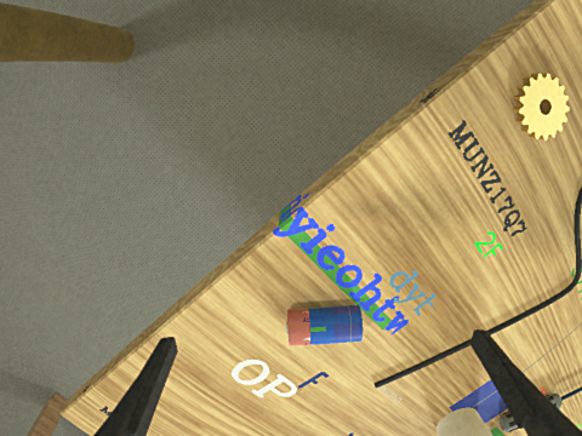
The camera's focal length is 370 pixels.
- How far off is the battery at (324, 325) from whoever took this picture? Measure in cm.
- approx. 23.4 cm
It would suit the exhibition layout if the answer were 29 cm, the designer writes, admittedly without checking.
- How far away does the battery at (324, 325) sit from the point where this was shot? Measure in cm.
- approx. 23.4 cm
